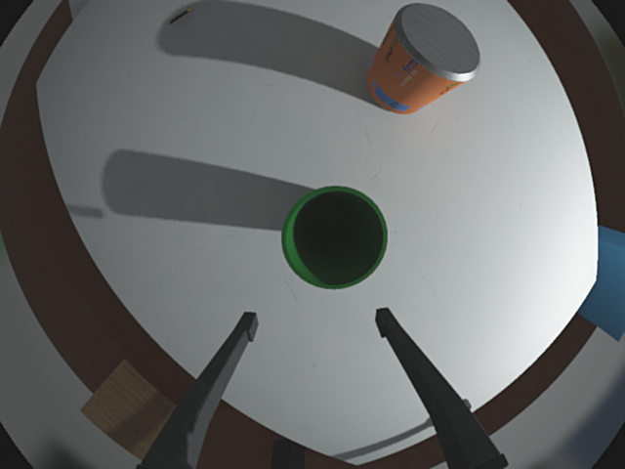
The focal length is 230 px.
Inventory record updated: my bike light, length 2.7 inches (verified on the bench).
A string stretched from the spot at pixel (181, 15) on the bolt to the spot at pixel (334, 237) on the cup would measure 14.7 inches.
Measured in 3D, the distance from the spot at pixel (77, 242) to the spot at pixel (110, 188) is 65.4 inches.
